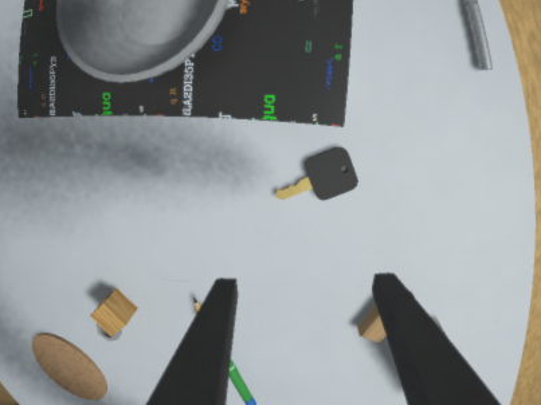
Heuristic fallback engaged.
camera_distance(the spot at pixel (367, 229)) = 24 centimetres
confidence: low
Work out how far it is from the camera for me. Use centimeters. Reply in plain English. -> Seen from the camera, the spot at pixel (367, 229) lies at a depth of 19.6 centimeters.
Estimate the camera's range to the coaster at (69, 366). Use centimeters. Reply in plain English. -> The distance between the lens and the coaster at (69, 366) is 26 centimeters.
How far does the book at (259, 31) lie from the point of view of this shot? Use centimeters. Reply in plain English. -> The range from the camera to the book at (259, 31) is 13.5 centimeters.
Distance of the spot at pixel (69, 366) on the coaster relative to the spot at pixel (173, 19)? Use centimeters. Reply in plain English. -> From the spot at pixel (69, 366) on the coaster to the spot at pixel (173, 19) it is 33.2 centimeters.
